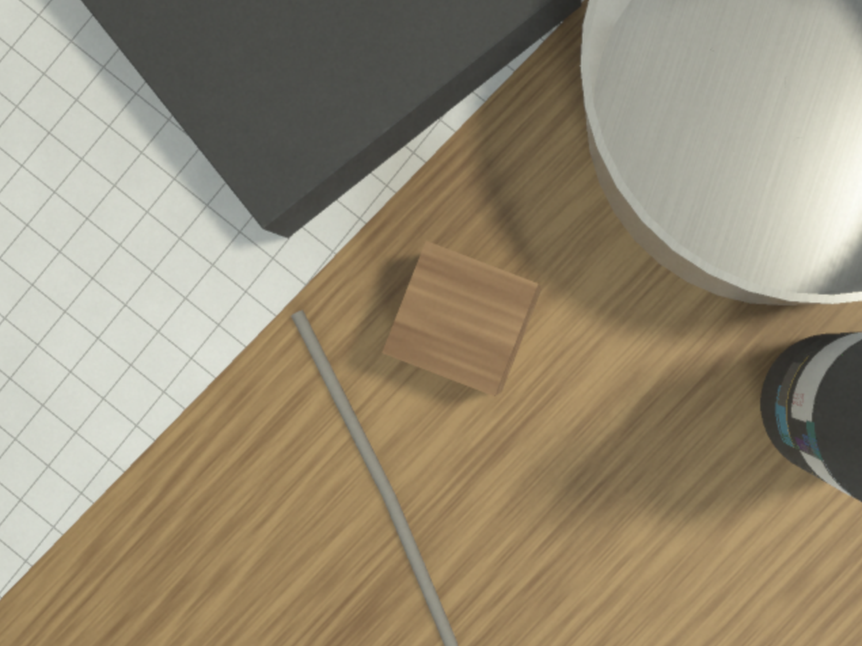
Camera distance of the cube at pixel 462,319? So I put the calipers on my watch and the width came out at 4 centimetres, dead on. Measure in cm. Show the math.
Real size ≈ 4.8 cm
Endpoints: (405, 297), (520, 341)
Size in the image = √((520 − 405)² + (341 − 297)²) = 123 px
Focal length ≈ 1190 px
Depth = focal length × real size / size in the image = 1190 × 4.8 / 123 = 46.4 cm
